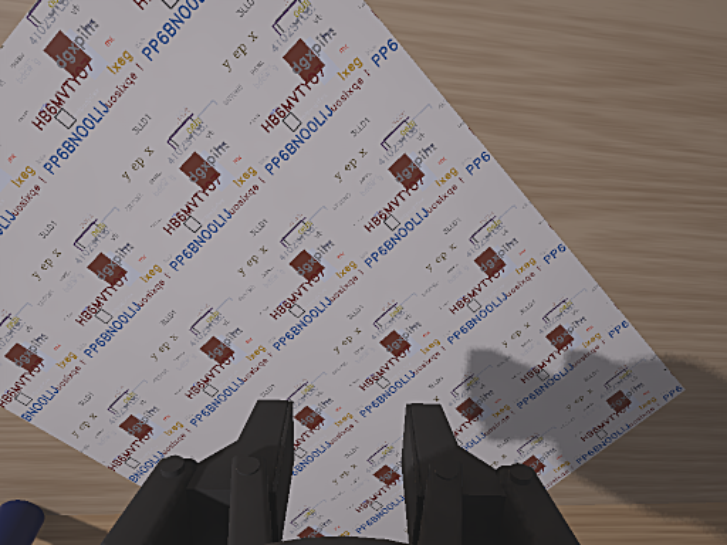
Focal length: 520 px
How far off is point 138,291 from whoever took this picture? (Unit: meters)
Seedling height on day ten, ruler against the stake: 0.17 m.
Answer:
About 0.201 m from the camera.
